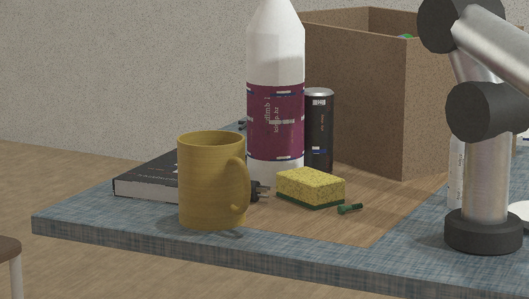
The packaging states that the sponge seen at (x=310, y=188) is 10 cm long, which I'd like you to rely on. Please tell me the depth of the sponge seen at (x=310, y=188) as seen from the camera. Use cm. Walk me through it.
True size ≈ 10.0 cm (your figure)
Endpoints: (276, 176), (344, 200)
Size in the image = √((344 − 276)² + (200 − 176)²) = 72 px
Focal length ≈ 960 px
Depth = focal length × true size / size in the image = 960 × 10.0 / 72 = 133.3 cm
